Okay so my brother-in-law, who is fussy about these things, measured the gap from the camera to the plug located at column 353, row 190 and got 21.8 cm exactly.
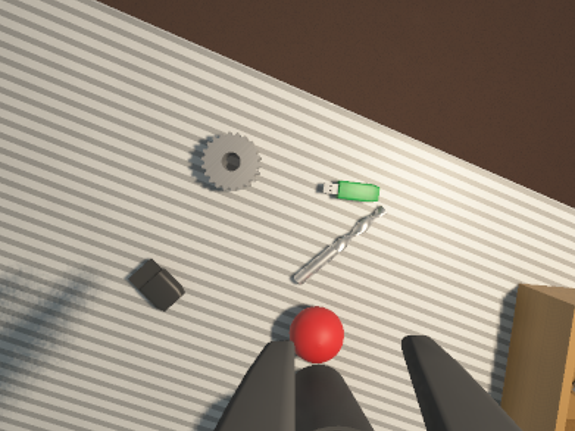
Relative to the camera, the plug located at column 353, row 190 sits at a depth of 21.8 cm.
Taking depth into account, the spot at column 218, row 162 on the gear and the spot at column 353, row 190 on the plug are 7.7 cm apart.
